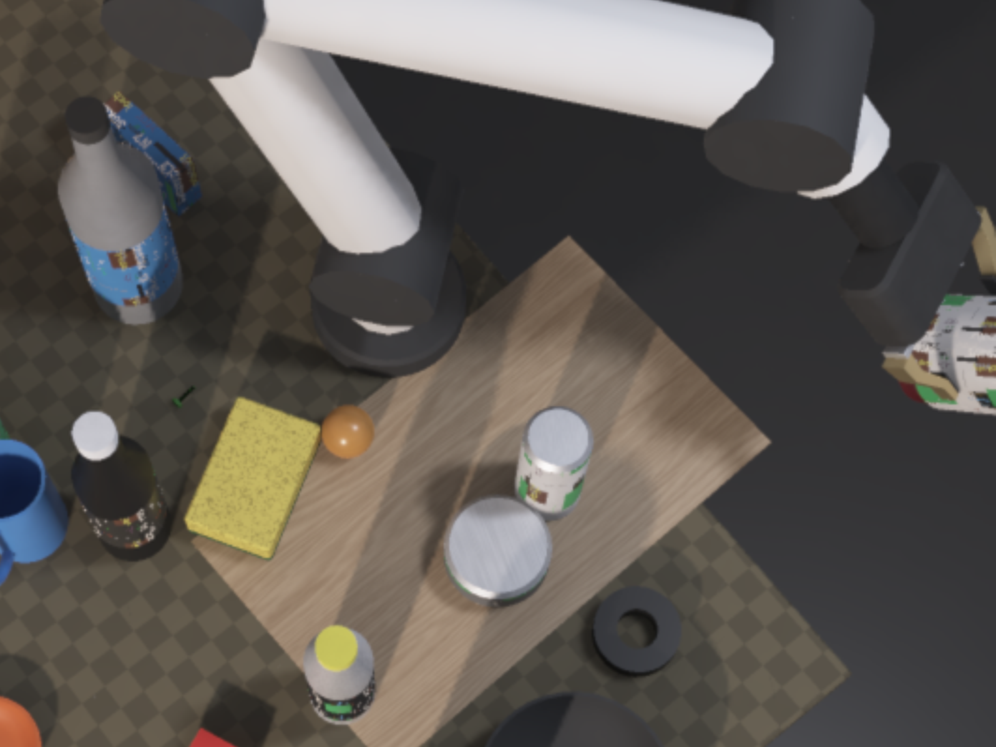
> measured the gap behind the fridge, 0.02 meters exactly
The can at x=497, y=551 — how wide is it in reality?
Roughly 0.08 meters
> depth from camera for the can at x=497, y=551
Roughly 1.62 meters
